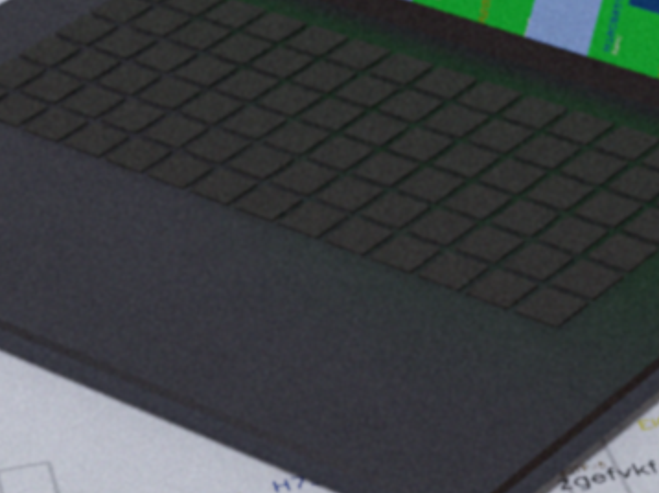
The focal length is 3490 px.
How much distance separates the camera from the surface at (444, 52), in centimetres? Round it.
122 cm

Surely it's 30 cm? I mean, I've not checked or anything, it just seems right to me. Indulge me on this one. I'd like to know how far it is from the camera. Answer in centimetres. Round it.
122 cm

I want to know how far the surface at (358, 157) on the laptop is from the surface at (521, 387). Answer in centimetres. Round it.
15 cm

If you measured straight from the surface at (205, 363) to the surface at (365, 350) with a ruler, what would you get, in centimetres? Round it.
5 cm

